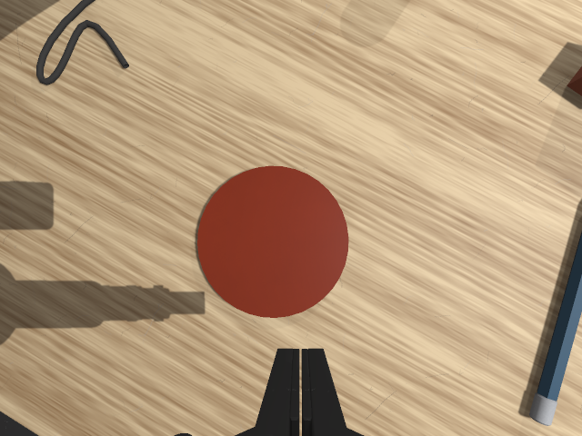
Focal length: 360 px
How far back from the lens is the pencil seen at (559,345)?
Depth: 0.202 m.
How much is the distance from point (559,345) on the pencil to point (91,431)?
Close to 0.285 m.
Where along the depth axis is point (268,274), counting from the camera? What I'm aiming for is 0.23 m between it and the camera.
Maybe 0.218 m.
